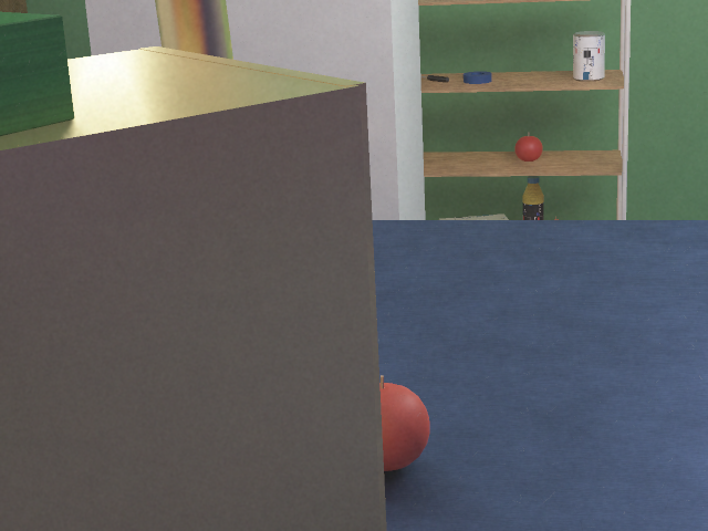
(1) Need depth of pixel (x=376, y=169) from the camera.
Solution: 224.4 cm
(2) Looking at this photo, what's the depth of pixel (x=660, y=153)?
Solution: 328 cm
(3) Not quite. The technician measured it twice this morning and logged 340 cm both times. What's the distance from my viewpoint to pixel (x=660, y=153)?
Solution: 340 cm
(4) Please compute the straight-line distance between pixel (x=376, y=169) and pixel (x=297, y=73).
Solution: 149.4 cm
